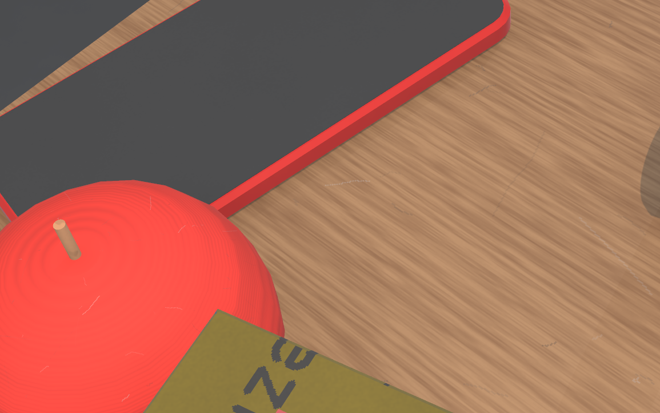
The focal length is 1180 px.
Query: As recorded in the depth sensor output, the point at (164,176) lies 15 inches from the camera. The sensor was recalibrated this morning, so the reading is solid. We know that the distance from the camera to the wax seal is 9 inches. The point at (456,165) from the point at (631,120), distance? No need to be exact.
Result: I get 2 inches.
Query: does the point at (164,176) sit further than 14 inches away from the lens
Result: Yes.
